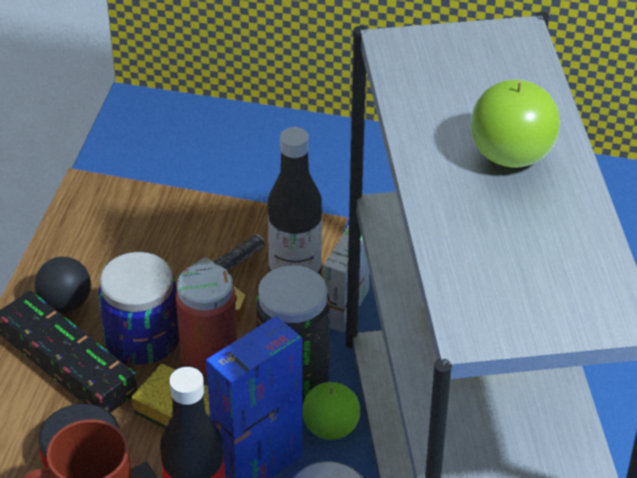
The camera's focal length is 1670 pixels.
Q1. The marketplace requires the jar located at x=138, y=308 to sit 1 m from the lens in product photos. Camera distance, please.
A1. 1.78 m.

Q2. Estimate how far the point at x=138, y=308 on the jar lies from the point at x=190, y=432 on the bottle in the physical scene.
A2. 0.26 m.

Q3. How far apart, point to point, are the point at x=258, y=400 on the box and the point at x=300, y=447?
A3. 0.13 m.

